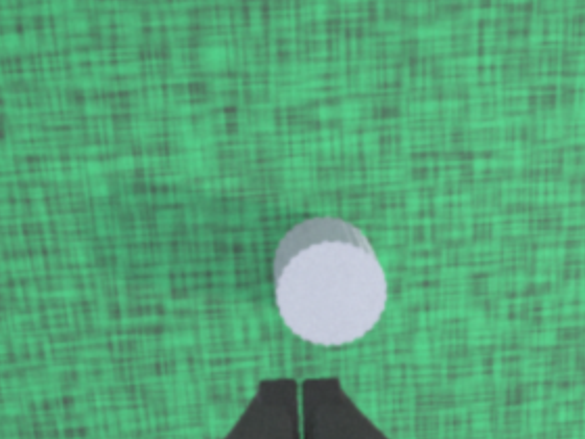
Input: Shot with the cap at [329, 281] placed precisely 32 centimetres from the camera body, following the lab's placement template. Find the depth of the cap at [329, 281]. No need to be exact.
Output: It's 32 centimetres.
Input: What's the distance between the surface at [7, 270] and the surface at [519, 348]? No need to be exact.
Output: It comes to 23 centimetres.
